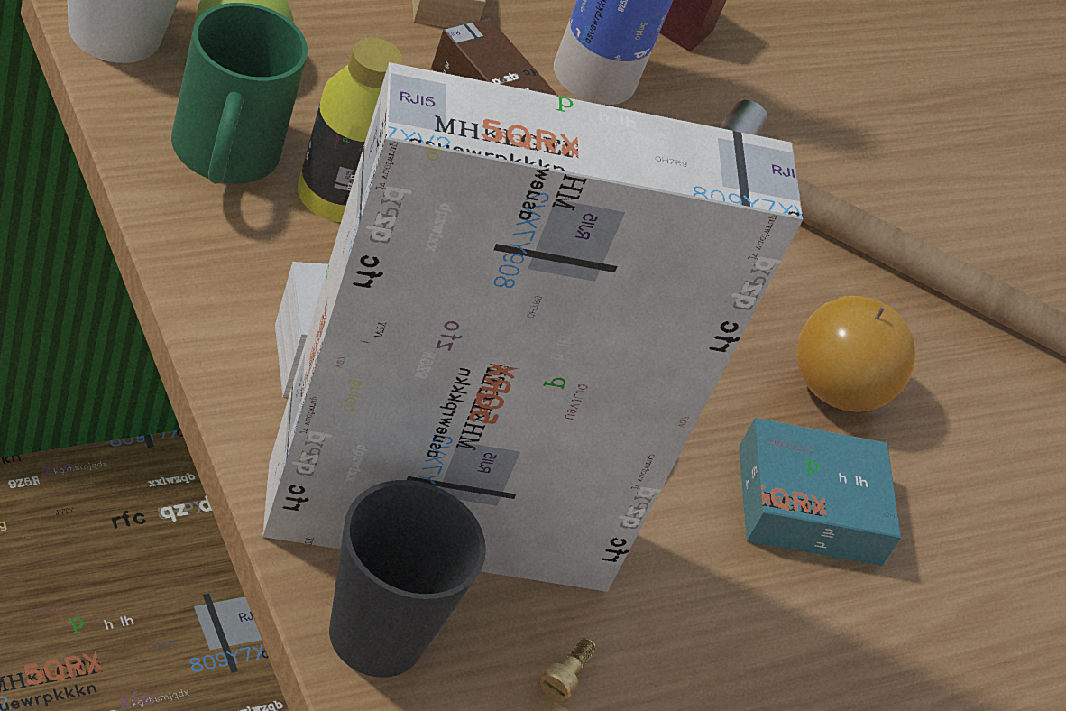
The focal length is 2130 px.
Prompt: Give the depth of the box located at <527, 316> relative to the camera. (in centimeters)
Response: 102 cm.

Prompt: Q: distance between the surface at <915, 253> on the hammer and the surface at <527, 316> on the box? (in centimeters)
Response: 47.5 cm.

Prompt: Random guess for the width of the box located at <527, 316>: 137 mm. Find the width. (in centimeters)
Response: 20.1 cm.

